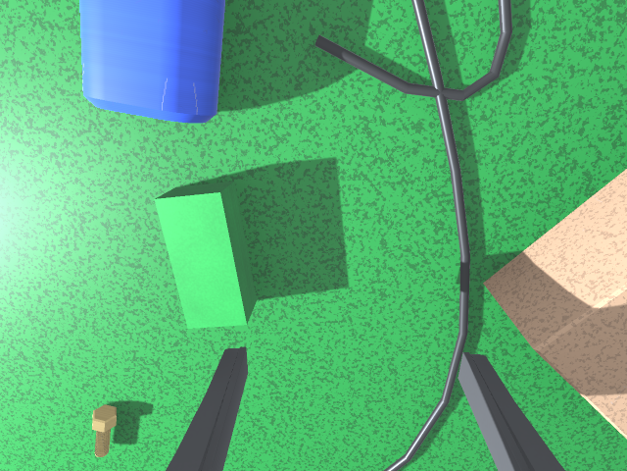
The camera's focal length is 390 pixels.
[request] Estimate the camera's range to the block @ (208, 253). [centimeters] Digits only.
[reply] 13
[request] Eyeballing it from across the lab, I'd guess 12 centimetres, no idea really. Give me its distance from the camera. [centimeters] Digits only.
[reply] 13
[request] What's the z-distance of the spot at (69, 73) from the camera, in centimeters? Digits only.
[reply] 13
